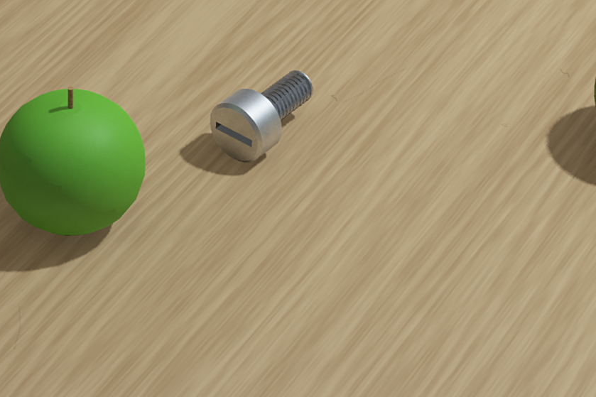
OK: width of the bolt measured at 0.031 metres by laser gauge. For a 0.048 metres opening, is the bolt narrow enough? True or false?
true
